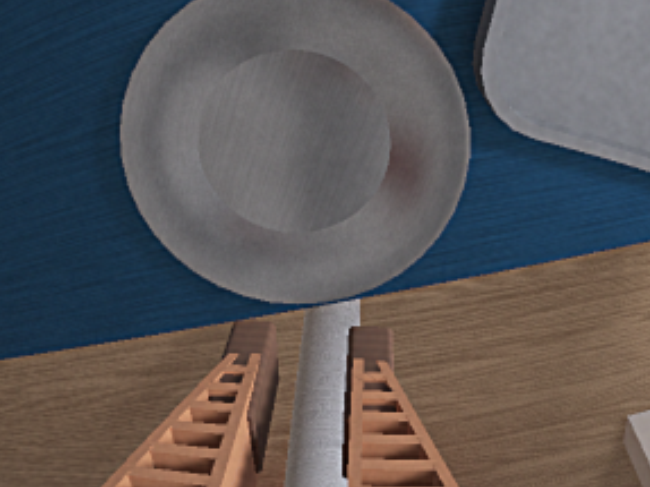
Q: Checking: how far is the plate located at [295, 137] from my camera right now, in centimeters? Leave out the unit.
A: 27.7
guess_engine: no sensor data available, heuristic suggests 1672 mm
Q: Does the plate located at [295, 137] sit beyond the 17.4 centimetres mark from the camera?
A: yes
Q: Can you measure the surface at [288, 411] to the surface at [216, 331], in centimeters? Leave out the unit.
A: 33
